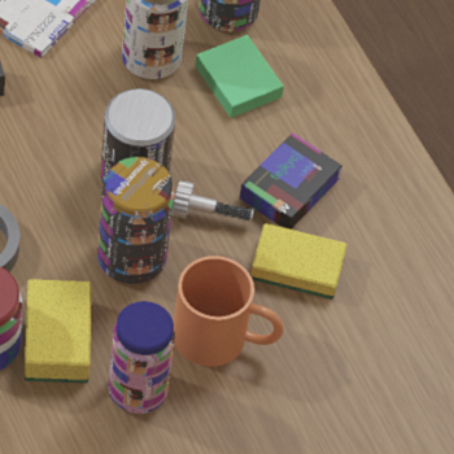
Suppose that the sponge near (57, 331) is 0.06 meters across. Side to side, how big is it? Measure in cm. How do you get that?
True size = 6.0 cm (from the question)
Answer: 6.0 cm
